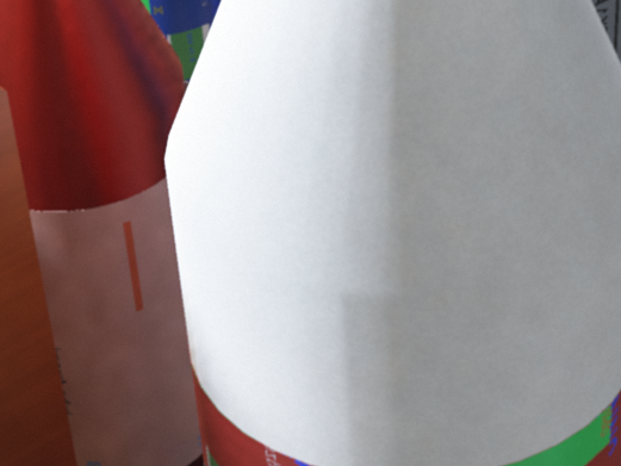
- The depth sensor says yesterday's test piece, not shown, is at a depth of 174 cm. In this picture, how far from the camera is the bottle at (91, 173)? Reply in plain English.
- The bottle at (91, 173) has a depth from the camera of 41.3 cm.
